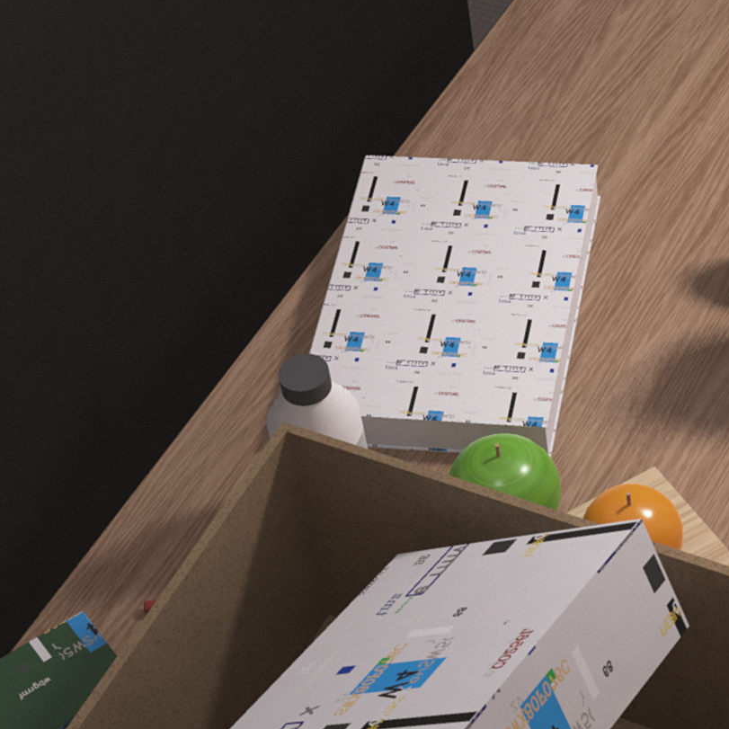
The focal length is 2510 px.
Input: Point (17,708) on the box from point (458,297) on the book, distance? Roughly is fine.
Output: approximately 42 cm
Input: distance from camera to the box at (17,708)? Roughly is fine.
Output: approximately 139 cm
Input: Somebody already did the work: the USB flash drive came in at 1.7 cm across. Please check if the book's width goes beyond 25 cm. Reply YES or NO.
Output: NO
